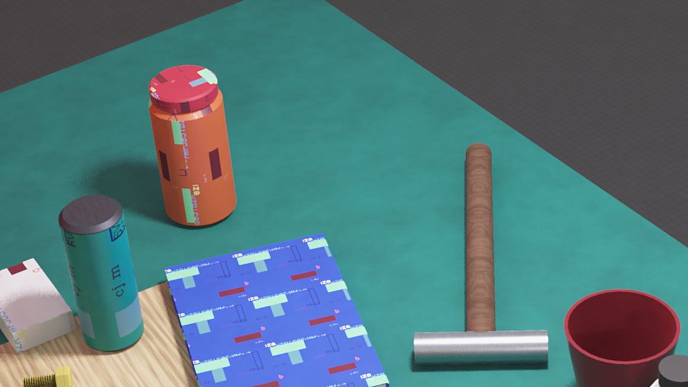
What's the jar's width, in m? ~0.07 meters
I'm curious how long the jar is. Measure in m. ~0.15 meters
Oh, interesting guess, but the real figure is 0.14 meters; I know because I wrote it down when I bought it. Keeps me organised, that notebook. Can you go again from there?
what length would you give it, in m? 0.14 meters
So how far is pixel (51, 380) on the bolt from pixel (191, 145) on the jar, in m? ~0.24 meters
